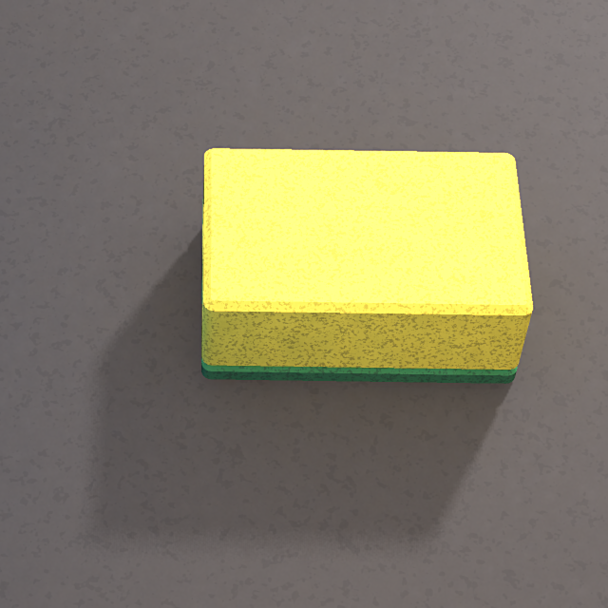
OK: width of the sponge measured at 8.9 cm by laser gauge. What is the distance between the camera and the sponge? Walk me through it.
True size = 8.9 cm (your figure)
Edges: (202, 263), (527, 268)
Size in the image = √((527 - 202)² + (268 - 263)²) = 325 px
Focal length ≈ 1920 px
Distance from the camera = focal length · true size / size in the image = 1920 · 8.9 / 325 = 52.6 cm
